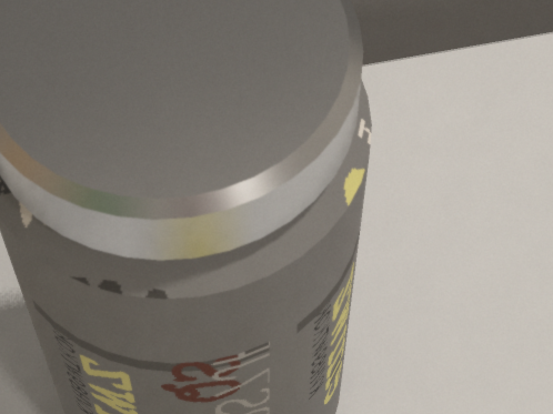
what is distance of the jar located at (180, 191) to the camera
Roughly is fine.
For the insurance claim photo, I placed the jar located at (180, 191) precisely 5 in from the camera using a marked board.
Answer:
5 in
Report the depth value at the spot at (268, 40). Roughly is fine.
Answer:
roughly 5 in
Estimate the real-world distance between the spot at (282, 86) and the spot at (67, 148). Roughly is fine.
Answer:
roughly 1 in
